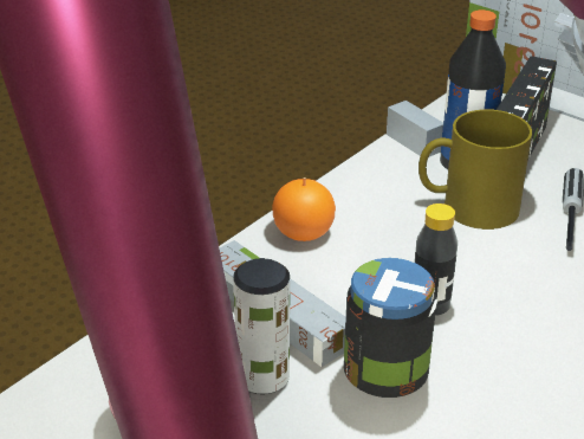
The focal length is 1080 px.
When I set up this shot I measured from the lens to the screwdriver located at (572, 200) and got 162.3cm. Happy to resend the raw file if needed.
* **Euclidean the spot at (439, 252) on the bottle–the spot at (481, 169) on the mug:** 21.9cm.
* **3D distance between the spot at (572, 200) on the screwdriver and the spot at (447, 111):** 23.8cm.
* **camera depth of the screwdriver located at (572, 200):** 162.3cm.
